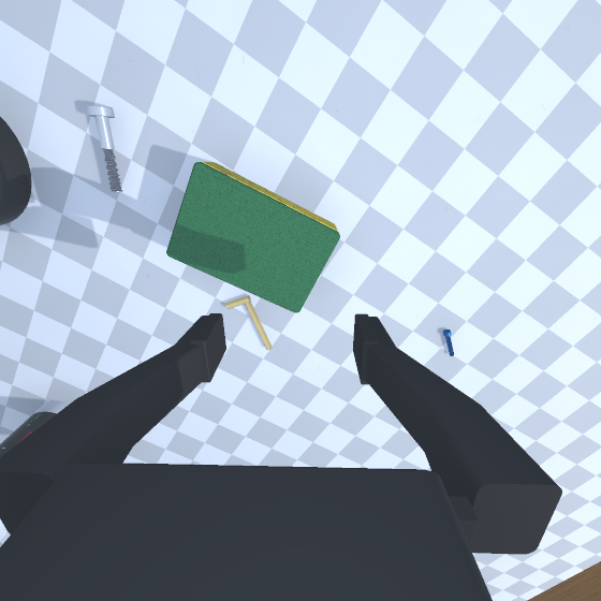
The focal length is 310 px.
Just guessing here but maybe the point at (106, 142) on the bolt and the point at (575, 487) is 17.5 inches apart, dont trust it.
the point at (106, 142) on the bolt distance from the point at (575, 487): 22.3 inches
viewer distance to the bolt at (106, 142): 8 inches
